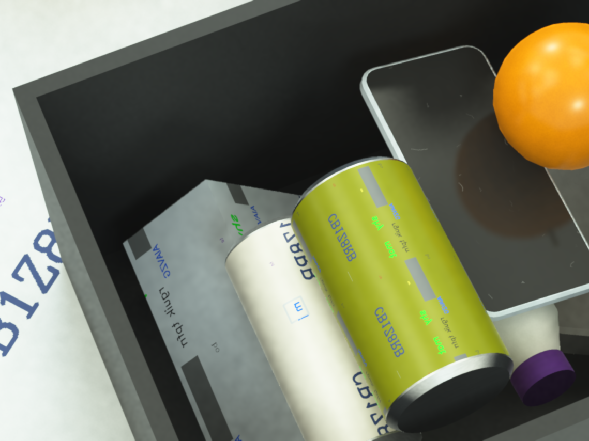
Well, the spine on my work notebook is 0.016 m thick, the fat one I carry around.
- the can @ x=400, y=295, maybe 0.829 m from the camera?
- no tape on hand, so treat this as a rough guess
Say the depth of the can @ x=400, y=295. Approximately 0.867 m.
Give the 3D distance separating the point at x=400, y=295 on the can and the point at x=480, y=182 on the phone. Approximately 0.115 m.
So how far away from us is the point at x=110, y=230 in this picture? Approximately 1.083 m.
